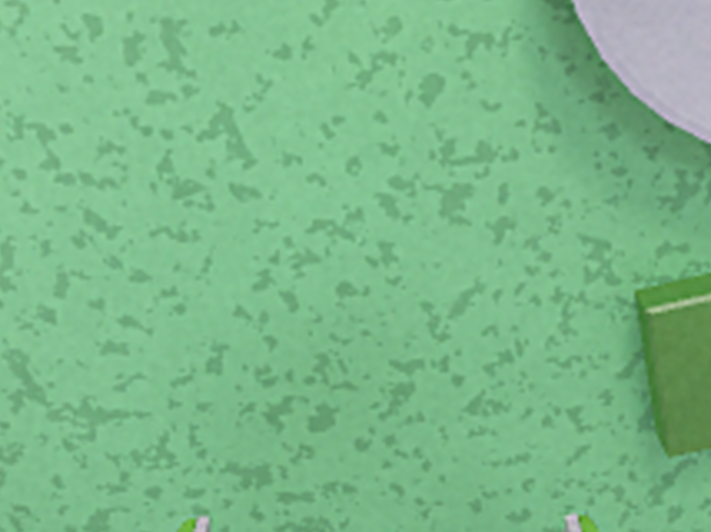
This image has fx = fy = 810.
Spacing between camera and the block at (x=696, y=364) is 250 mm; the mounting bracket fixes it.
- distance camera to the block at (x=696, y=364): 250 mm
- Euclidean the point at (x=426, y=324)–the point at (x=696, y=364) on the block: 85 mm
